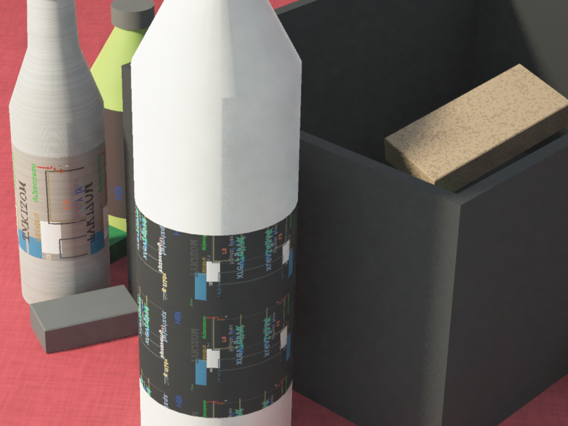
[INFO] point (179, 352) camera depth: 806 millimeters
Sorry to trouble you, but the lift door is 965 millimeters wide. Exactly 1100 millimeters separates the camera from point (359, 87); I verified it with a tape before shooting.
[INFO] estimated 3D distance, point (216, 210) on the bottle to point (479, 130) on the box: 356 millimeters
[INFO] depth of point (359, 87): 1100 millimeters
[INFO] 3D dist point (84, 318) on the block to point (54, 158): 104 millimeters
